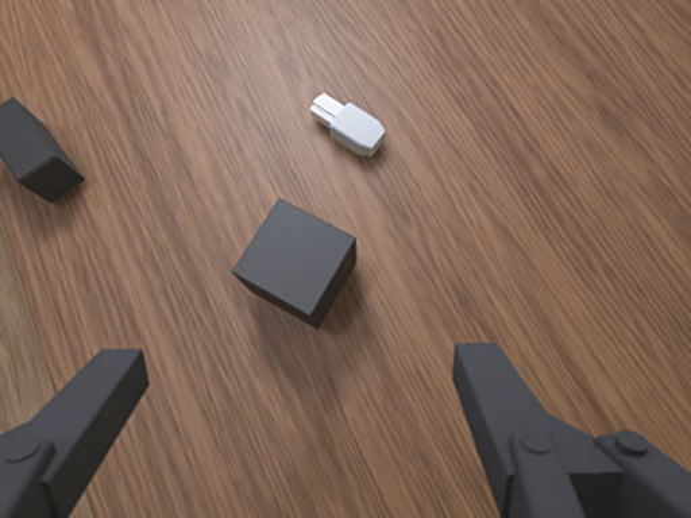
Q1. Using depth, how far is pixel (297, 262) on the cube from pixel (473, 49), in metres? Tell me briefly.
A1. Straight-line distance, pixel (297, 262) on the cube to pixel (473, 49): 0.166 metres.

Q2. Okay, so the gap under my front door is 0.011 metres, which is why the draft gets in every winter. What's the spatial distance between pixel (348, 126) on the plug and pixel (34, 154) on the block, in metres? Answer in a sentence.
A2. Going straight from pixel (348, 126) on the plug to pixel (34, 154) on the block covers 0.151 metres.

